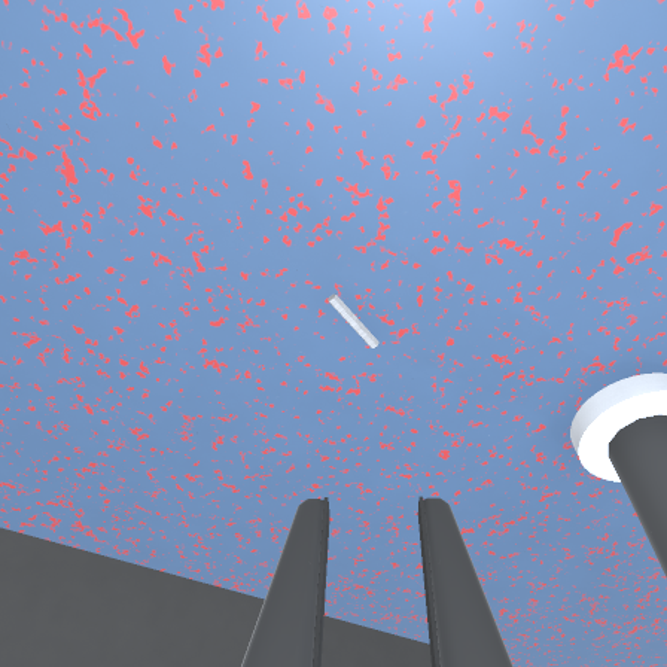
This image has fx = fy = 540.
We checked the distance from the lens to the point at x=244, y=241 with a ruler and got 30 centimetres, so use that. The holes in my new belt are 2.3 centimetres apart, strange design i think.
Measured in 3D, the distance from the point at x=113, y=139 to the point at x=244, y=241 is 7.9 centimetres.
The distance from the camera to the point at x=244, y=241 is 30 centimetres.
